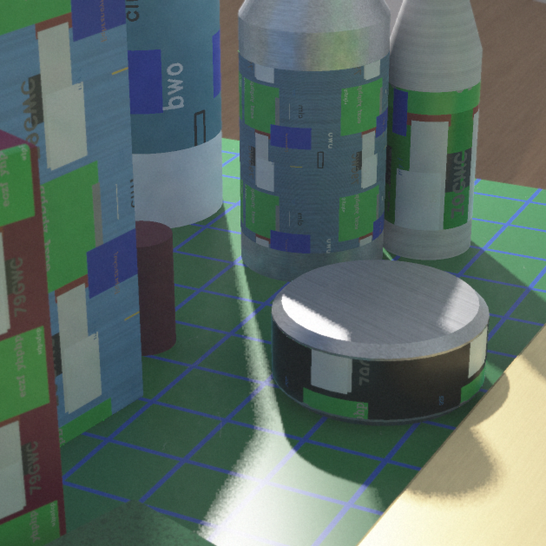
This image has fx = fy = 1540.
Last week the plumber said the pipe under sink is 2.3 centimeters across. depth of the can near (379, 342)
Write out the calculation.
Actual size ≈ 8.2 cm
Edge pixels: (272, 342), (487, 342)
Apparent size = 487 - 272 = 215 px
Depth = focal length × actual size / apparent size = 1540 × 8.2 / 215 = 58.7 cm
